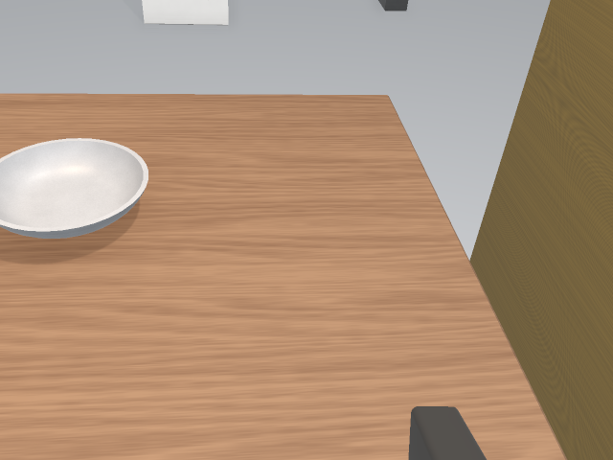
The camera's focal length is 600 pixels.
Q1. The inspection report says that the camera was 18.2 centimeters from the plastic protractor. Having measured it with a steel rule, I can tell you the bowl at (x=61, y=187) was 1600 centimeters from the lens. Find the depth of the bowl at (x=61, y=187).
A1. 1600 centimeters can't be right. It looks like about 35.9 centimeters.

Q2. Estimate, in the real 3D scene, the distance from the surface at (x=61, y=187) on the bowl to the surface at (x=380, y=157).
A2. 20.8 centimeters.

